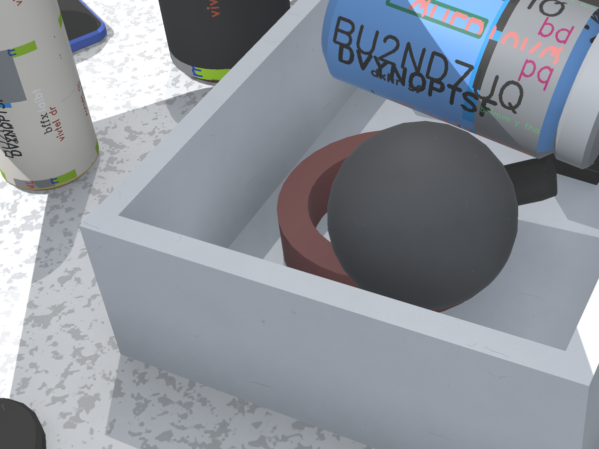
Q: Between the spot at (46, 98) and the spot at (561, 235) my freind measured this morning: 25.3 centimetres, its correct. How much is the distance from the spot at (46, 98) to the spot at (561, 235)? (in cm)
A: It comes to 25.3 centimetres.
